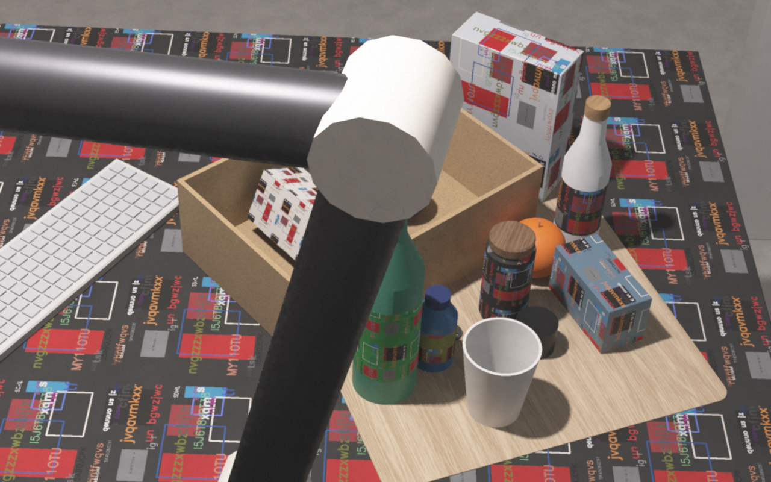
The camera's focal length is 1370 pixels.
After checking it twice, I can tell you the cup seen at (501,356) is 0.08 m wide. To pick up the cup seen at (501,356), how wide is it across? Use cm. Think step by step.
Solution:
Physical span = 8.0 cm (from the question)
No estimate is needed, so the answer is 8.0 cm.
